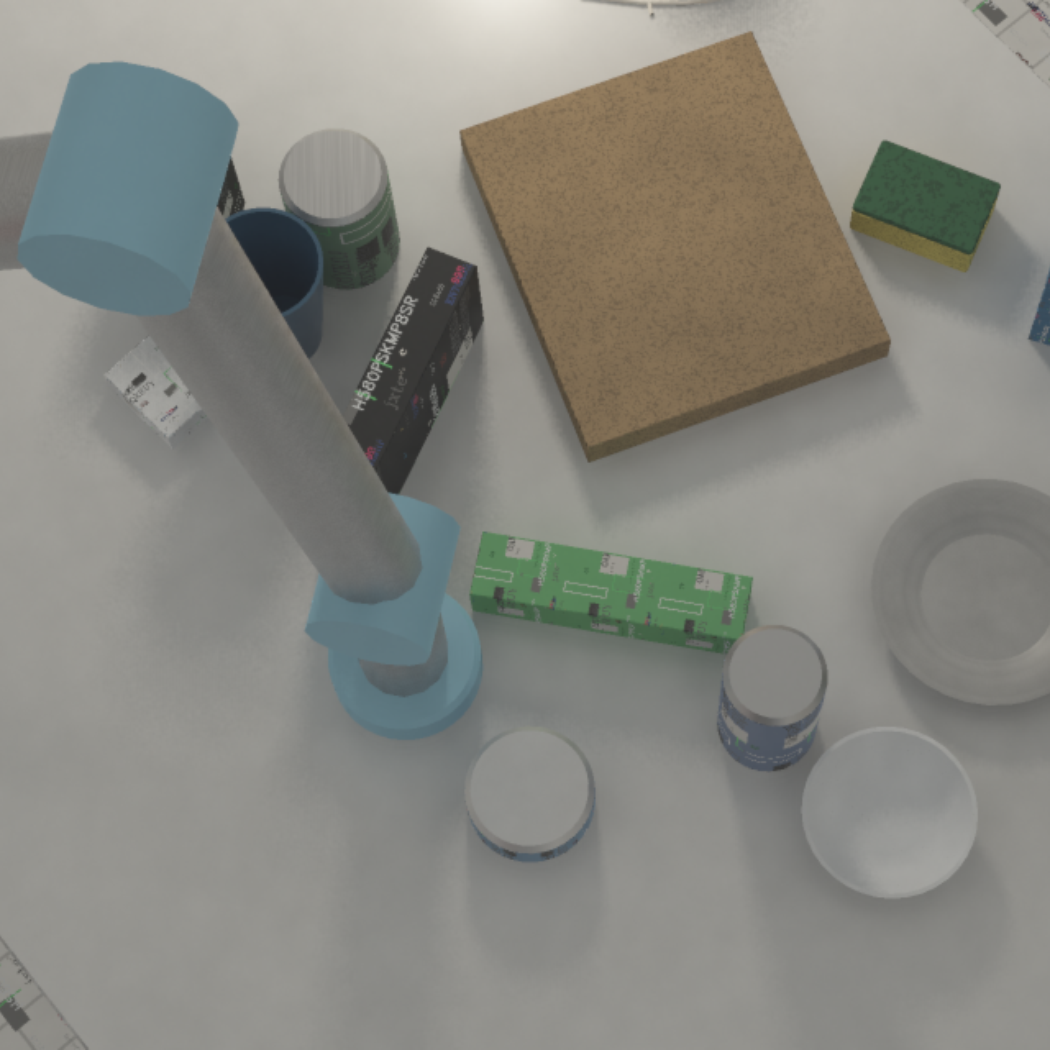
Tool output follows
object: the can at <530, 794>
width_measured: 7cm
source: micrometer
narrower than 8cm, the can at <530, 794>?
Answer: yep
